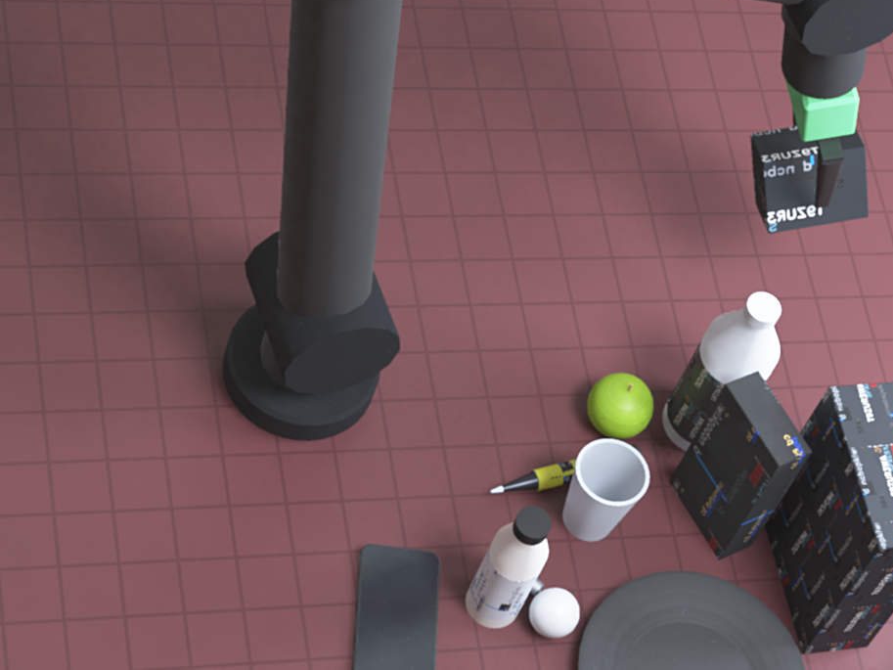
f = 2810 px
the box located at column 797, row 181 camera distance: 2.5 metres
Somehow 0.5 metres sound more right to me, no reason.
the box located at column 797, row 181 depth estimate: 2.5 metres
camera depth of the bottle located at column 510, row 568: 2.33 metres
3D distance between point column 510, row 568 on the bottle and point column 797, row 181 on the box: 0.44 metres
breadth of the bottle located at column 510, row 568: 0.05 metres
